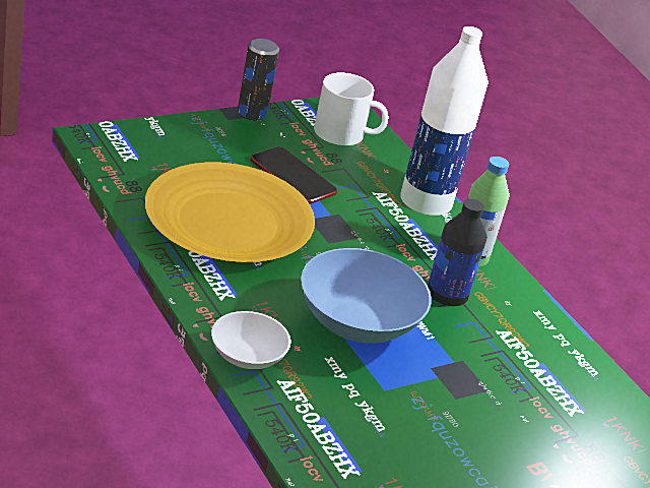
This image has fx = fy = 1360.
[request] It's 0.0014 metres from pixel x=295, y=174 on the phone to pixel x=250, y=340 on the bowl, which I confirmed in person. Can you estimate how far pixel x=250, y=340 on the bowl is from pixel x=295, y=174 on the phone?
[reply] It looks closer to 0.43 metres, so I'd double-check that 0.0014 metres.
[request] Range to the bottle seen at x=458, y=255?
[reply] 1.96 metres
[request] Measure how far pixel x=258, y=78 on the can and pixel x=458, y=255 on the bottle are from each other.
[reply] 0.53 metres
